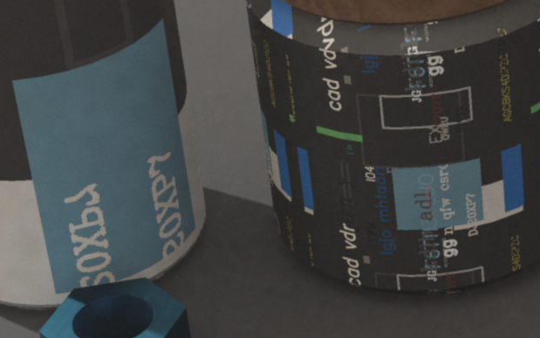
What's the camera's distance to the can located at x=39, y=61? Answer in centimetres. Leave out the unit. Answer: 52.2
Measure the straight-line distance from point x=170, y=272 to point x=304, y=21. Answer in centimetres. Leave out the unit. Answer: 9.2
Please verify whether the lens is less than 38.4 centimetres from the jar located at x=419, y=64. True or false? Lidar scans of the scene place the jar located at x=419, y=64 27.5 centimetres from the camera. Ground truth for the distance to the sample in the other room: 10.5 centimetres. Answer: true
